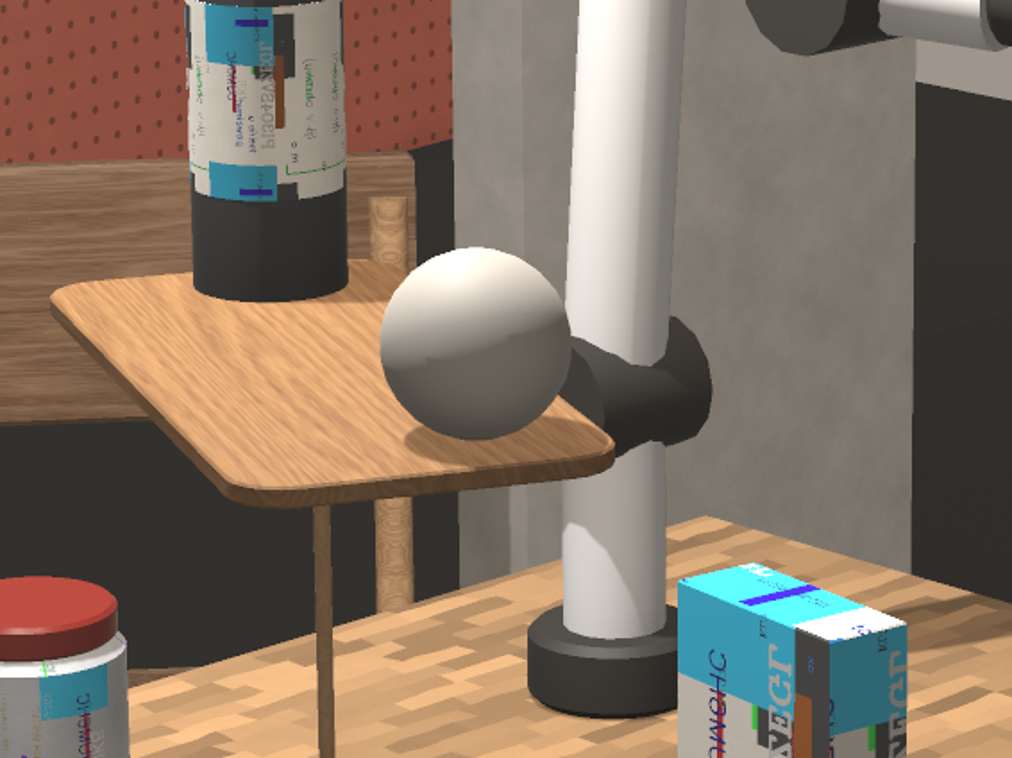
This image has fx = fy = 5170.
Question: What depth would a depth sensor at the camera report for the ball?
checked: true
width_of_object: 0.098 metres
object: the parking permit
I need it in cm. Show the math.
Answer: Actual size ≈ 6.5 cm
Edges: (381, 345), (571, 345)
Size in the image = 571 − 381 = 190 px
Depth = focal length × actual size ÷ size in the image = 5170 × 6.5 ÷ 190 = 176.9 cm
